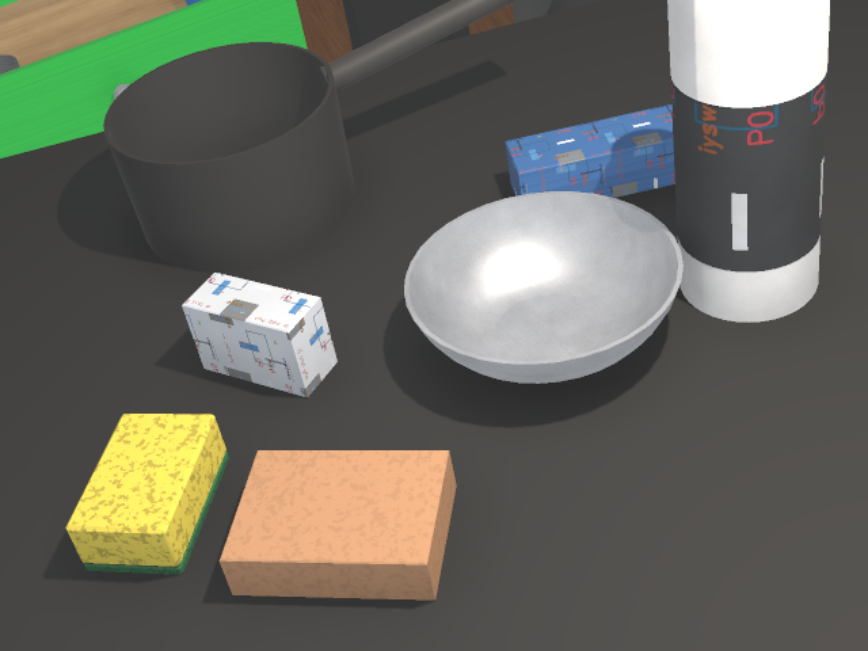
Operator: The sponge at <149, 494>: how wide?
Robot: 7 centimetres
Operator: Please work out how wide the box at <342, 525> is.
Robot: About 12 centimetres across.
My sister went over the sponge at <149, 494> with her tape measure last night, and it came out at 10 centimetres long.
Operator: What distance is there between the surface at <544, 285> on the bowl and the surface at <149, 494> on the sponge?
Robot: 30 centimetres
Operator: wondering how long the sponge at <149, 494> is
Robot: It's 10 centimetres.
